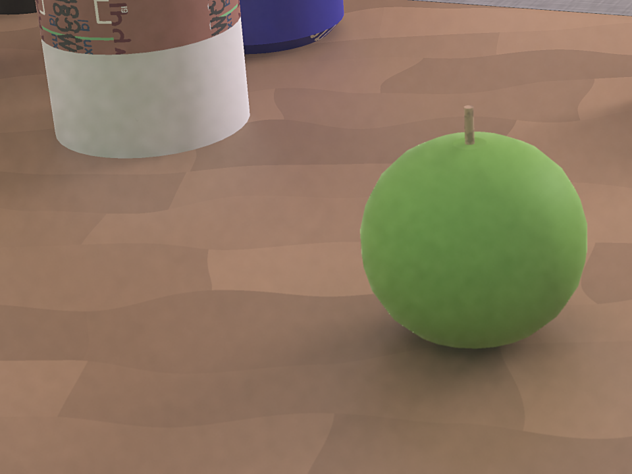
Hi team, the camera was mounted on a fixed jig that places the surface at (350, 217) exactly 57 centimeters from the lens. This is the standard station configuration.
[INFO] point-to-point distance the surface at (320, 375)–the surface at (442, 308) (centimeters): 5
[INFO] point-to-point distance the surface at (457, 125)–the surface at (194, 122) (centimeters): 11
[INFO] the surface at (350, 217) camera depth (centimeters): 57
